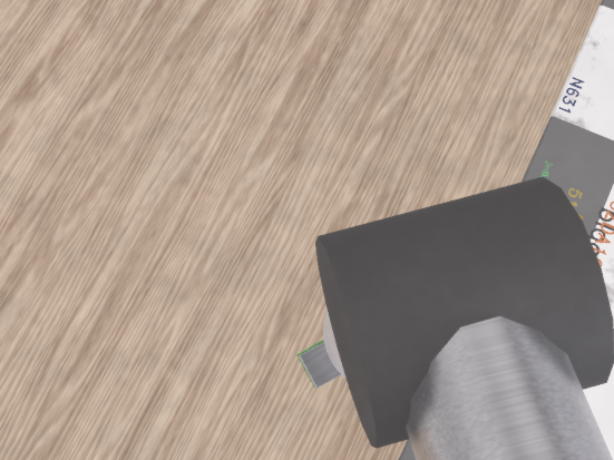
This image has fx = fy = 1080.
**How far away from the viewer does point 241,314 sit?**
approximately 185.1 centimetres

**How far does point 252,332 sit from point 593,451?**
approximately 152.4 centimetres

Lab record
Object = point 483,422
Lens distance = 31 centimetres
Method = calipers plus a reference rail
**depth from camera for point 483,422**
31 centimetres

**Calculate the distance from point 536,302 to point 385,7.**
approximately 165.2 centimetres

